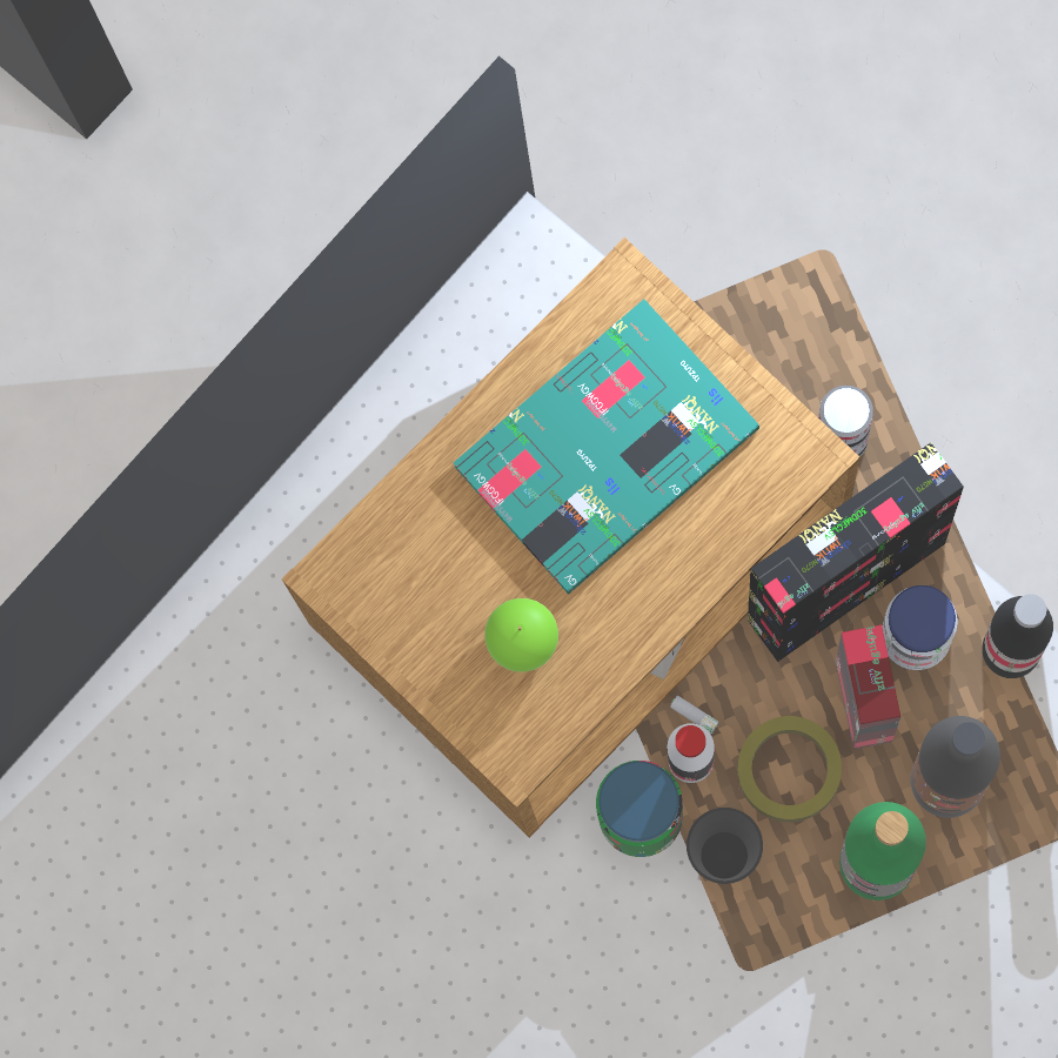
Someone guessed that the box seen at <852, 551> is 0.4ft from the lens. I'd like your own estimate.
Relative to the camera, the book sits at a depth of 11.7ft.
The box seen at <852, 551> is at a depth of 11.5ft.
